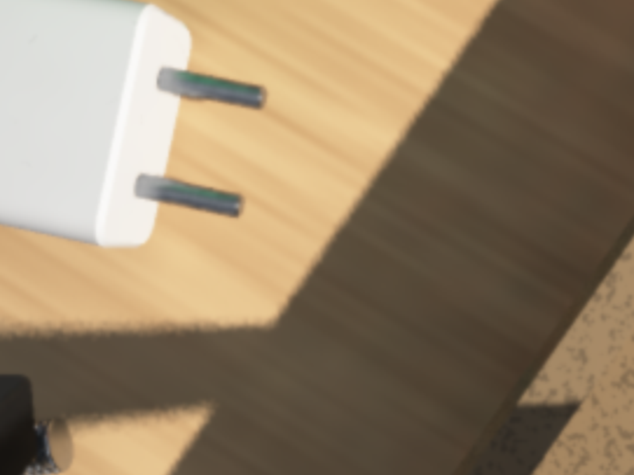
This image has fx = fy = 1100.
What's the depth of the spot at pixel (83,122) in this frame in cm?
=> 18.5 centimeters
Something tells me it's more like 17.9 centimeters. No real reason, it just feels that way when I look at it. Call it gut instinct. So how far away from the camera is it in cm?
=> 18.5 centimeters
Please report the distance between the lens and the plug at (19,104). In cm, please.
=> 18.8 centimeters
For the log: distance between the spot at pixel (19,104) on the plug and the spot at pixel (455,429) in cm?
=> 9.3 centimeters
